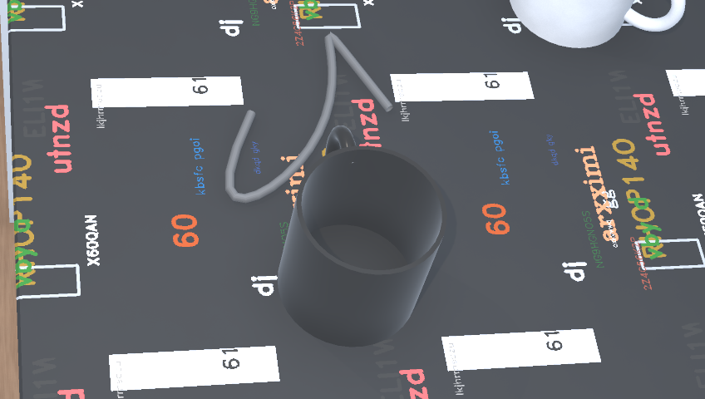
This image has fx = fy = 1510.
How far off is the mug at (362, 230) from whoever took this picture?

Approx. 1004 millimetres.

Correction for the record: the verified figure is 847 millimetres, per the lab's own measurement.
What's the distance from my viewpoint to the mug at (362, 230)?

847 millimetres.

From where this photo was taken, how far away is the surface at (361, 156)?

Approx. 791 millimetres.

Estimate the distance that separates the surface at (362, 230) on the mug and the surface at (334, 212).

Approx. 23 millimetres.

